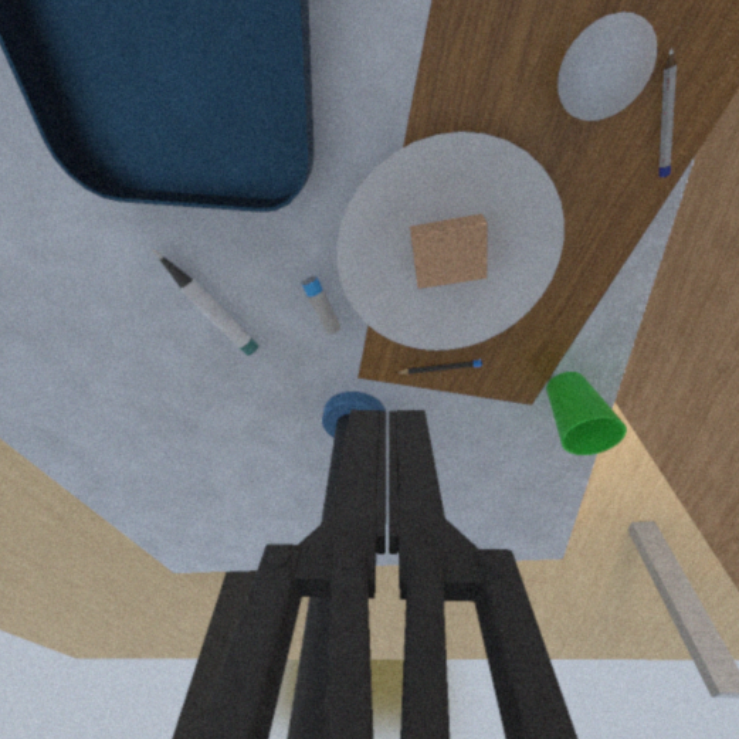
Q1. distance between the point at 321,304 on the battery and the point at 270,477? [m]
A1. approx. 0.376 metres

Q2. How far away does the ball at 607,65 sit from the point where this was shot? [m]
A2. approx. 0.227 metres

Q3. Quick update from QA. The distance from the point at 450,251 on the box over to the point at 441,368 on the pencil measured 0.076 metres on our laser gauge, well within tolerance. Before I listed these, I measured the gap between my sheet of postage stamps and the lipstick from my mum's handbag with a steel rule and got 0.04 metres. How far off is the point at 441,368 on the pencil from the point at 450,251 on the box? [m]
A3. 0.076 metres

